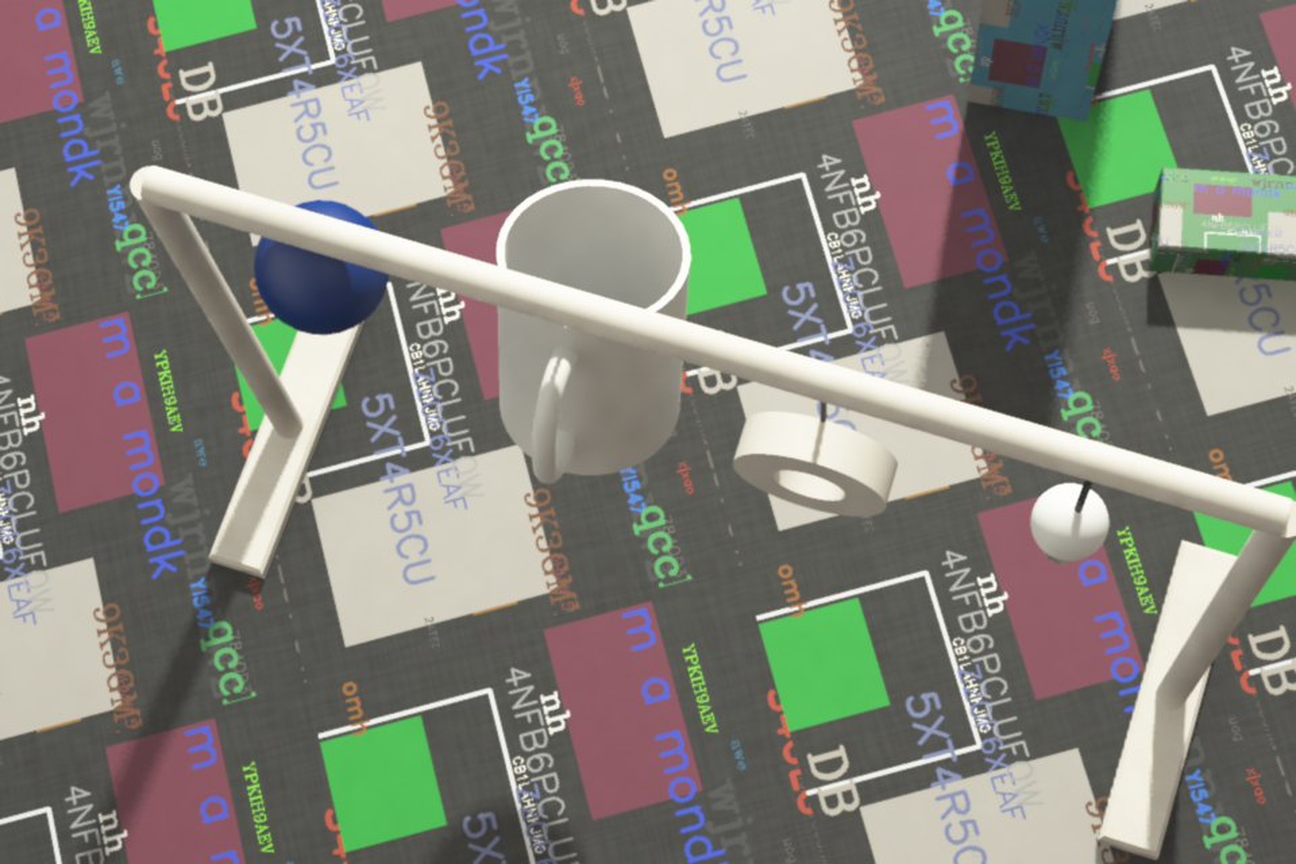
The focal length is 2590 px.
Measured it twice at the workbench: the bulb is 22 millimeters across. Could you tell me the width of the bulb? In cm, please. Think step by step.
Physical size ≈ 2.2 cm (your figure)
No estimate is needed, so the answer is 2.2 cm.
